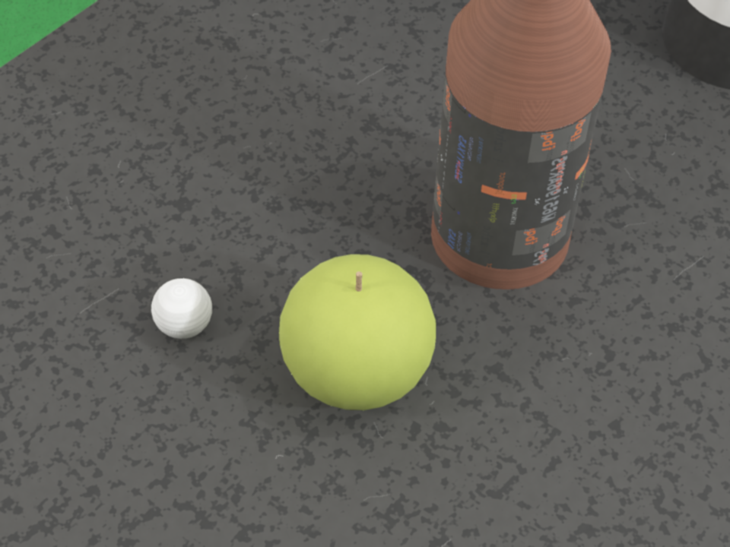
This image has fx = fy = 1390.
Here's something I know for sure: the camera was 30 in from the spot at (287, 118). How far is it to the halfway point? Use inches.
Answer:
It works out to 15 in.
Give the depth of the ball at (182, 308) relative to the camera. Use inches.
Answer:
The camera is 25.6 in from the ball at (182, 308).
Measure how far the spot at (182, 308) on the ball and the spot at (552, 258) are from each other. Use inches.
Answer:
7.2 in
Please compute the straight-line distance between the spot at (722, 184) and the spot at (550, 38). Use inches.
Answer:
Straight line: 8 in.
